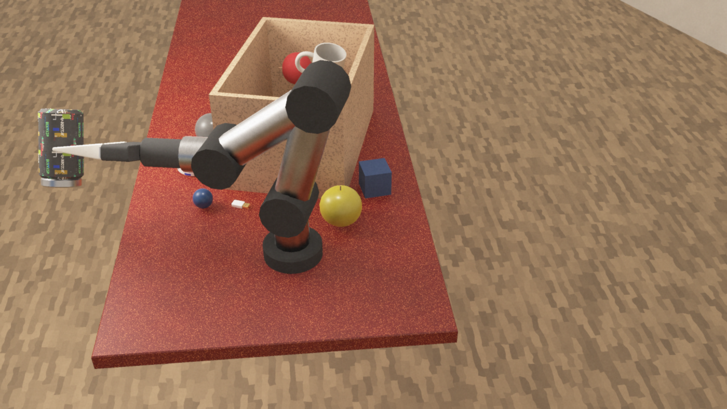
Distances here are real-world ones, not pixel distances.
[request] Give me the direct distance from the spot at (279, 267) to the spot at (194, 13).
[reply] 4.1 ft.
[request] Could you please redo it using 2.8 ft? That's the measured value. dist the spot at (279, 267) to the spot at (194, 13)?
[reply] 2.8 ft.
